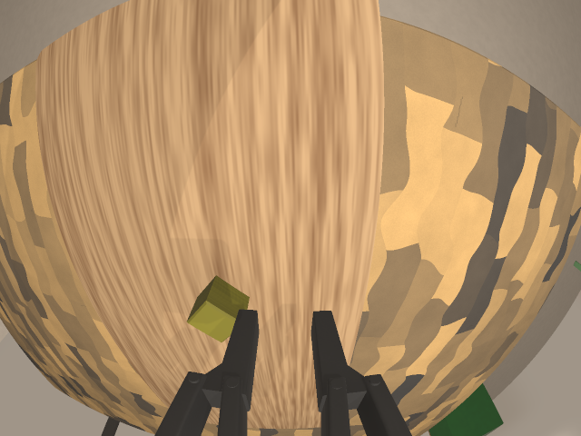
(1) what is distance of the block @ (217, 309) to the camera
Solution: The distance between the lens and the block @ (217, 309) is 12.7cm.
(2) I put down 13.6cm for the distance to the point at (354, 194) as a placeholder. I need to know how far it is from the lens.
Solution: The point at (354, 194) is at a depth of 13cm.
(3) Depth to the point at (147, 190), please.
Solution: The range from the camera to the point at (147, 190) is 12.7cm.
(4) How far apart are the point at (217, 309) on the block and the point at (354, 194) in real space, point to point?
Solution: The segment joining the point at (217, 309) on the block and the point at (354, 194) has a length of 10.1cm.
